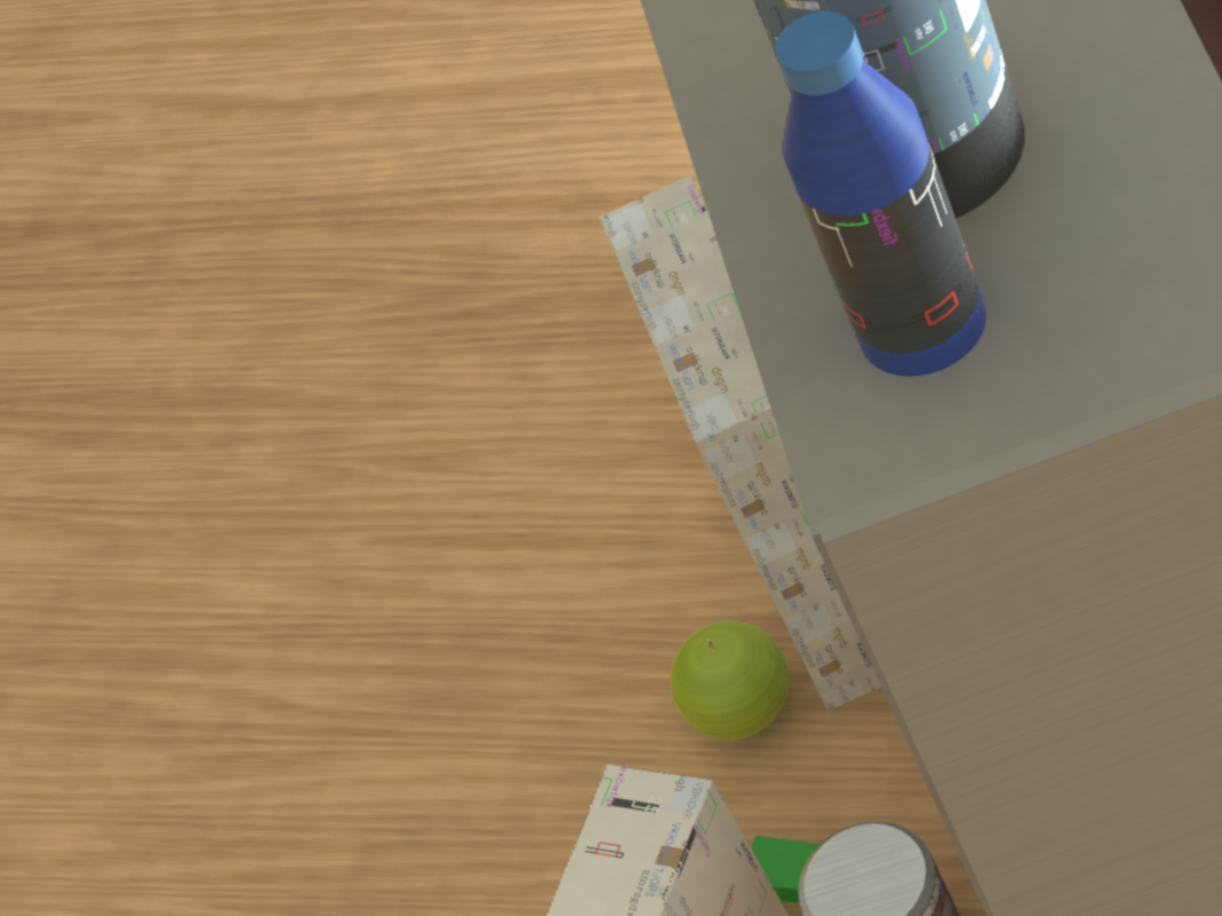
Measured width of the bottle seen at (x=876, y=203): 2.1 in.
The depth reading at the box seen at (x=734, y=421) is 63.6 in.
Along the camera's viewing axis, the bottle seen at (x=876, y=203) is 45.4 in out.
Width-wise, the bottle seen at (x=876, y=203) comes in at 2.1 in.
